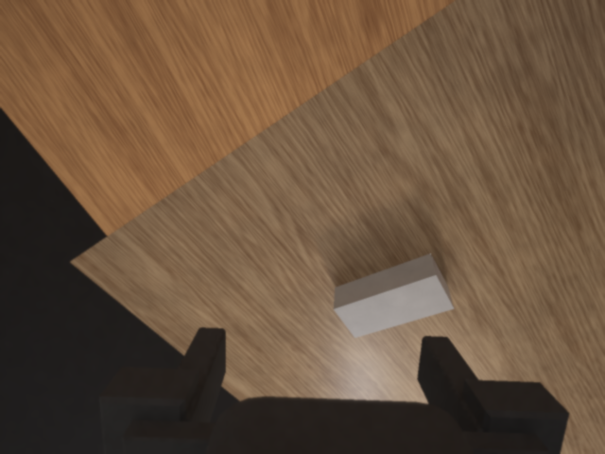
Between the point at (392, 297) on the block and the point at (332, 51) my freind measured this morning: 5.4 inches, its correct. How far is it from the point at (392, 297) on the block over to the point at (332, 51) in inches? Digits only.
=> 5.4
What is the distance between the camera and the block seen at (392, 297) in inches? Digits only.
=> 9
